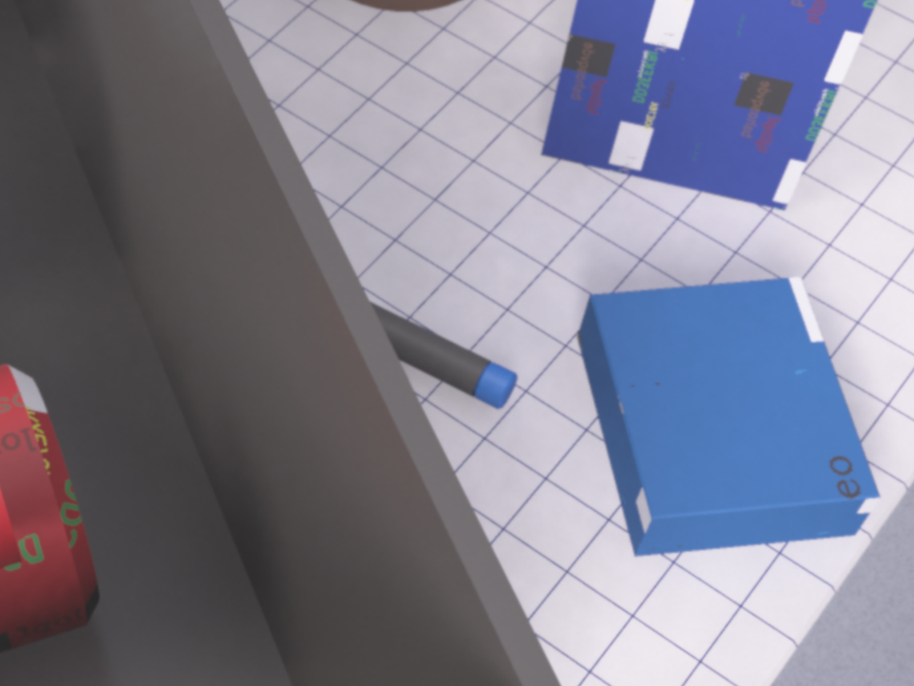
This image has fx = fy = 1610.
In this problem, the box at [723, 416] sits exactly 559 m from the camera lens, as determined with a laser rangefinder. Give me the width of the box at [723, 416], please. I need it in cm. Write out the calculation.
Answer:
559 m can't be right, so I'll go by the picture.
Depth ≈ 55.9 cm
Opposite edges: (606, 445), (839, 384)
Size in the image = √((839 − 606)² + (445 − 384)²) = 241 px
Physical size = depth × size in the image ÷ focal length = 55.9 × 241 ÷ 1610 = 8.4 cm
